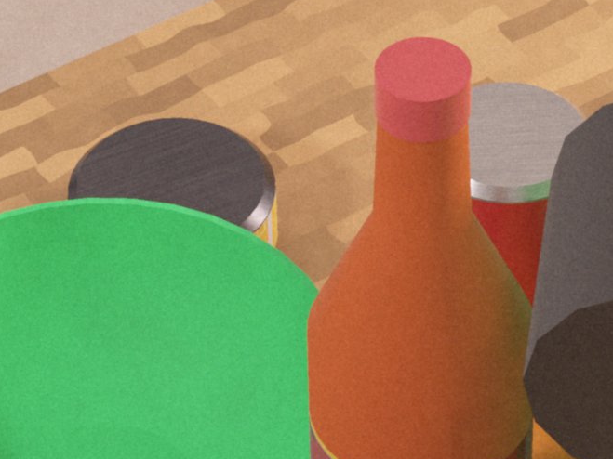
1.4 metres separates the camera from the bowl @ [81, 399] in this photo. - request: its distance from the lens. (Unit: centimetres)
From what you told me, 140 centimeters.
